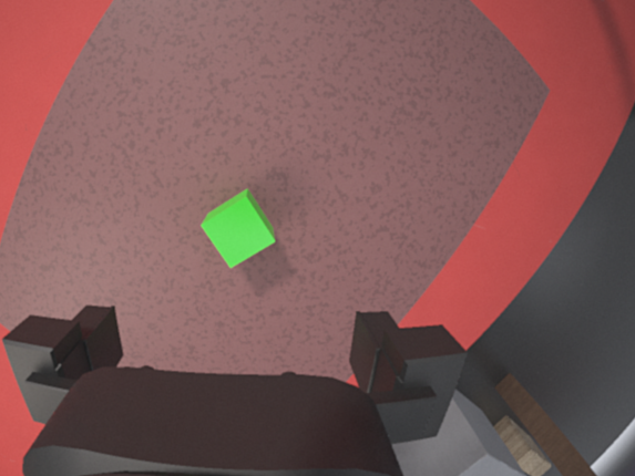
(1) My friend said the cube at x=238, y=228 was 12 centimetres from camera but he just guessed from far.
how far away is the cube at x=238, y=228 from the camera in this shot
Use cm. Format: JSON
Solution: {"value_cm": 21.8}
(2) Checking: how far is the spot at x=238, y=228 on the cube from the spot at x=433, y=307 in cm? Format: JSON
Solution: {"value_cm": 19.4}
